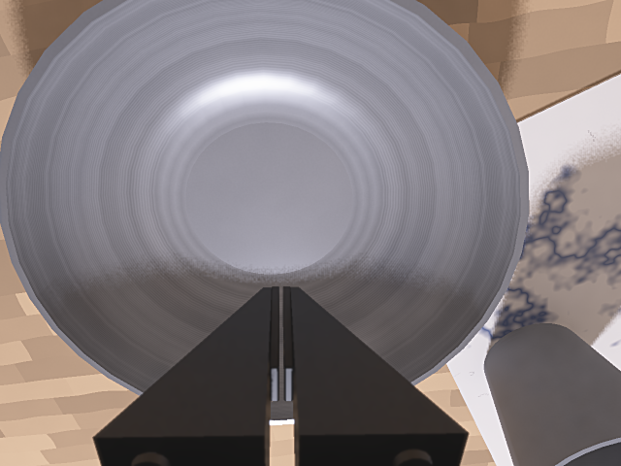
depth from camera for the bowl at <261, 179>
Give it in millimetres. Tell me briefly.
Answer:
Its depth is about 197 mm.
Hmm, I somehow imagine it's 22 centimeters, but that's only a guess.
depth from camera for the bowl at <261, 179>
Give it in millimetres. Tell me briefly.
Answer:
It's 197 mm away.
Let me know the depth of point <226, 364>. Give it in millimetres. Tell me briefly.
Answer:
That's 76 mm.
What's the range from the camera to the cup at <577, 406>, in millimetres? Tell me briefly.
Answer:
Somewhere near 199 mm.
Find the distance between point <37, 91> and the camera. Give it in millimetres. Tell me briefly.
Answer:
It's about 131 mm away.
